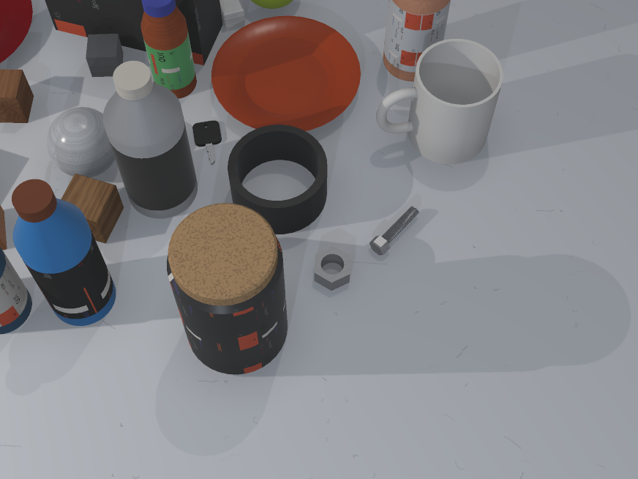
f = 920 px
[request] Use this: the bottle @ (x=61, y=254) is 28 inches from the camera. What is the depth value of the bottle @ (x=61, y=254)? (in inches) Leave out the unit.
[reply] 28
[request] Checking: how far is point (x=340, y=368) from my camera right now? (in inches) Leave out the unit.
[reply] 31.4
